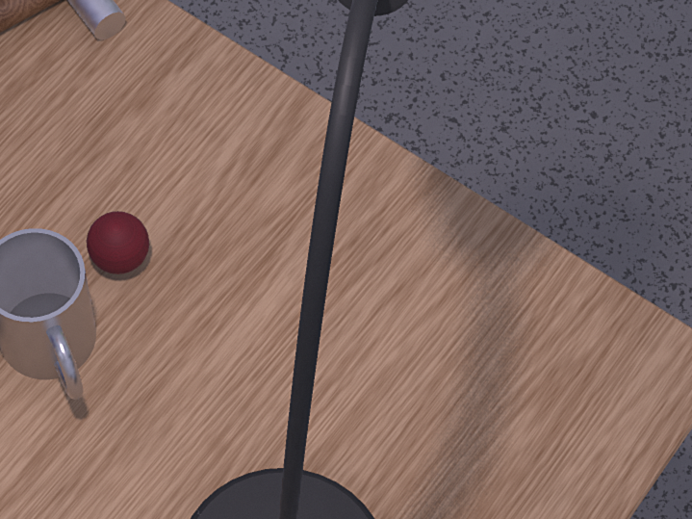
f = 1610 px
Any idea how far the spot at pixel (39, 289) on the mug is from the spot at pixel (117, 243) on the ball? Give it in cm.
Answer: approximately 6 cm
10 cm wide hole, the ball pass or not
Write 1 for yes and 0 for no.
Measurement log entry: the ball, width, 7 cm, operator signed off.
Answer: 1
